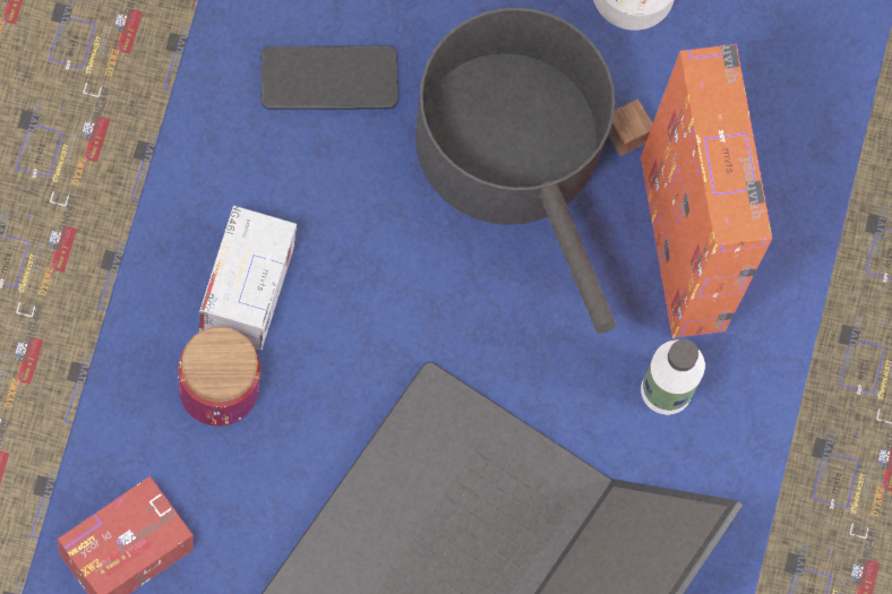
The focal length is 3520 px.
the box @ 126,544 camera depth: 3.53 meters
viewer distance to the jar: 3.55 meters
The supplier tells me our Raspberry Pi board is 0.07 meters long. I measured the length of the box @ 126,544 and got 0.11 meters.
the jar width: 0.07 meters
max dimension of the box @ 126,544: 0.11 meters
